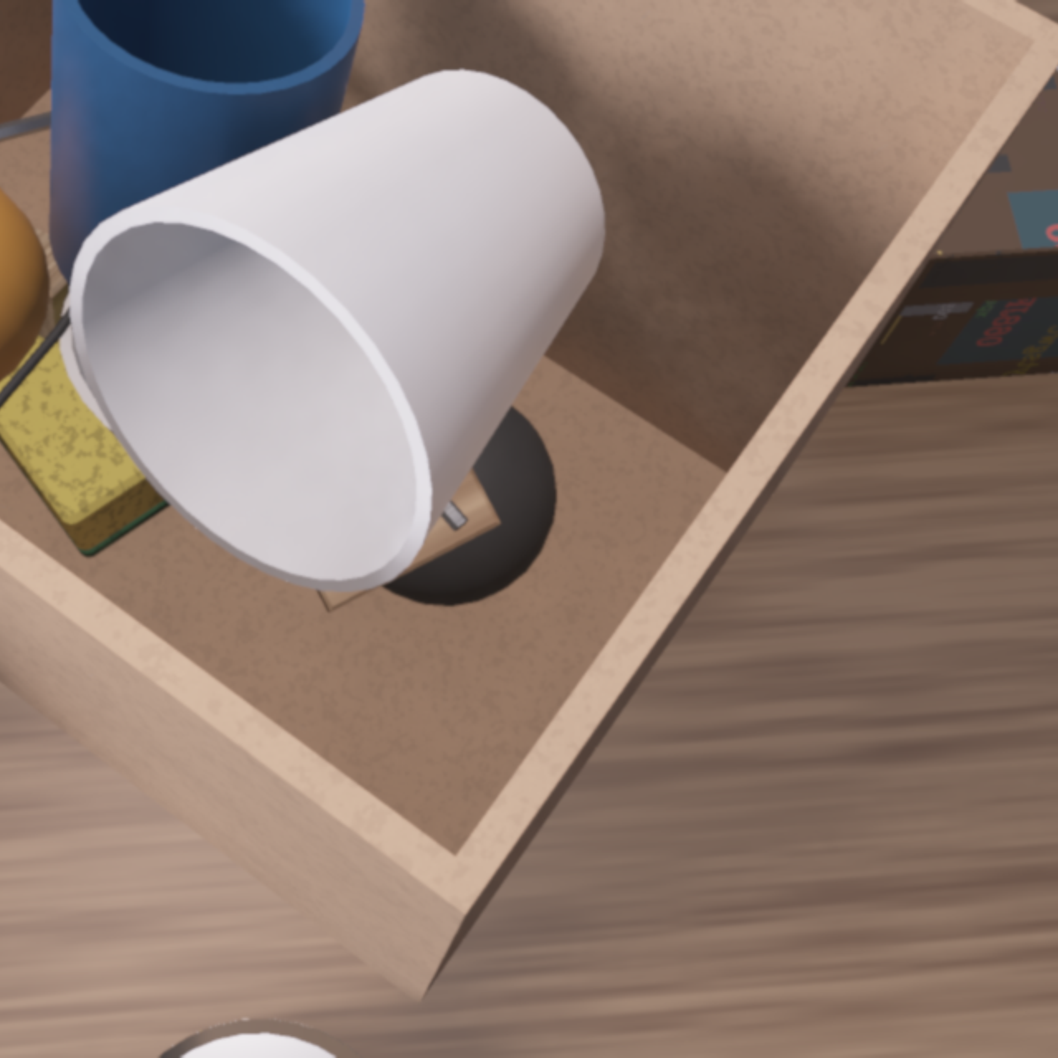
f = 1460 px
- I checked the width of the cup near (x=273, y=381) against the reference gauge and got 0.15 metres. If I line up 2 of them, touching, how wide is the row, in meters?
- 0.3 metres
